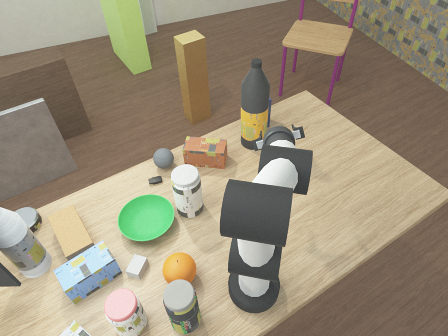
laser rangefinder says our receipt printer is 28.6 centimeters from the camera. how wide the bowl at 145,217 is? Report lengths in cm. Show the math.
Depth ≈ 98.6 cm
Edge pixels: (119, 228), (173, 207)
Span in the image = √((173 - 119)² + (228 - 207)²) = 58 px
Focal length ≈ 350 px
True span = depth × span in the image / focal length = 98.6 × 58 / 350 = 16.3 cm
